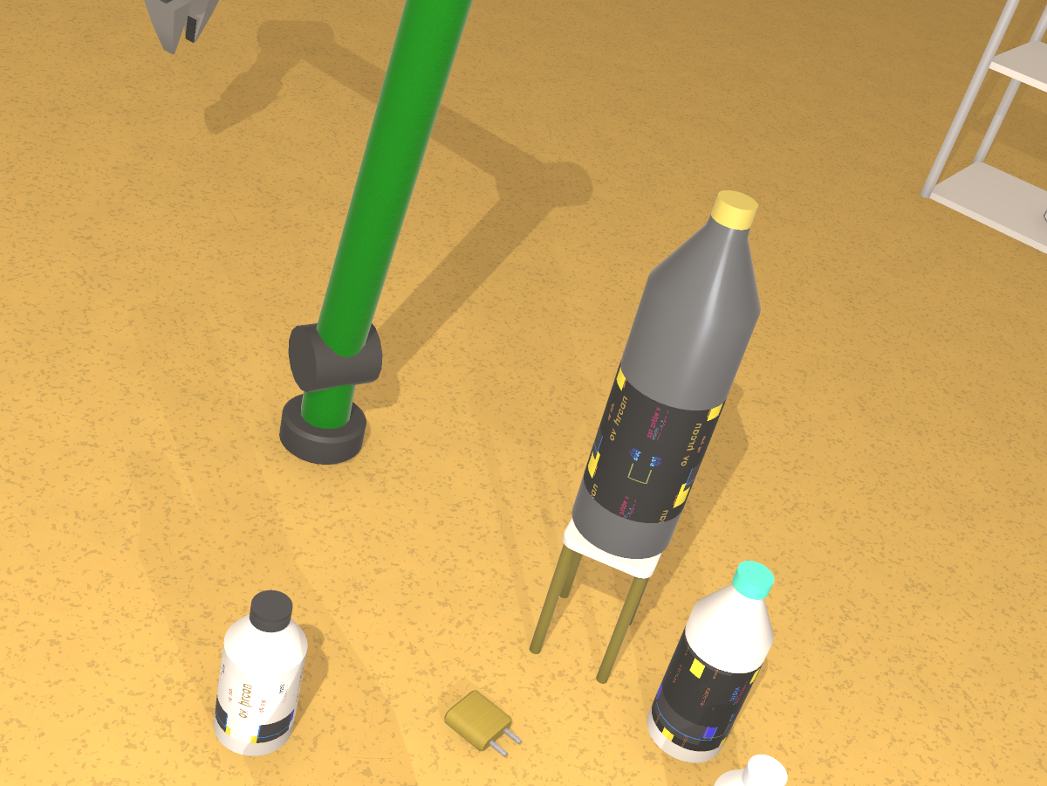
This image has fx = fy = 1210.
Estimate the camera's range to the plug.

99 centimeters

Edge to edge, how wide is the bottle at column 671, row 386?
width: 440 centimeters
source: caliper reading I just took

It looks closer to 8.5 centimeters, so I'd double-check that 440 centimeters.

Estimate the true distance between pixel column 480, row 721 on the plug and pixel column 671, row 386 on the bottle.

32 centimeters

